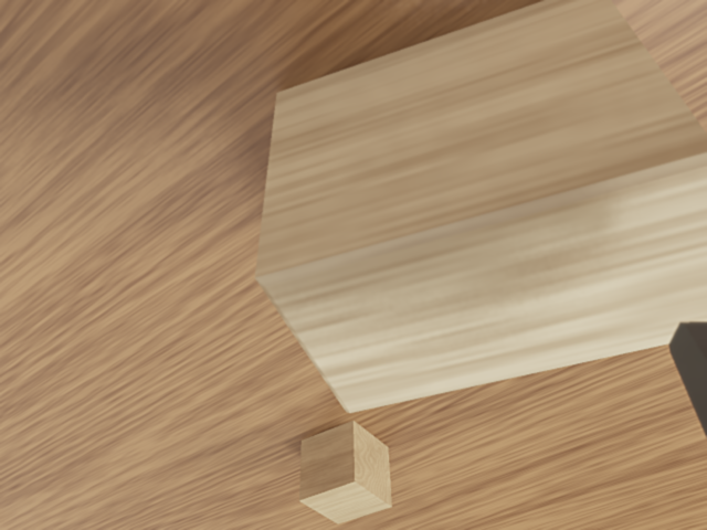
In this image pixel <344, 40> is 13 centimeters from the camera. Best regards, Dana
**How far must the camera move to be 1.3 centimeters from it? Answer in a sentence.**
Going by the figure you gave, it's 11.7 centimeters.

